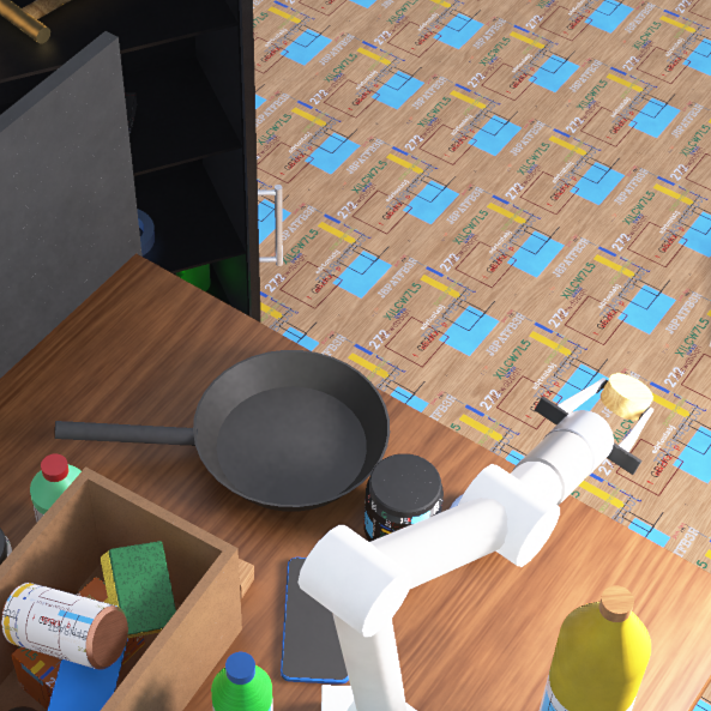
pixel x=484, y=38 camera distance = 360 cm
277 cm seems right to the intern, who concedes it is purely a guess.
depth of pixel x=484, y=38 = 360 cm
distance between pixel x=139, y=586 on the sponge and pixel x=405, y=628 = 33 cm
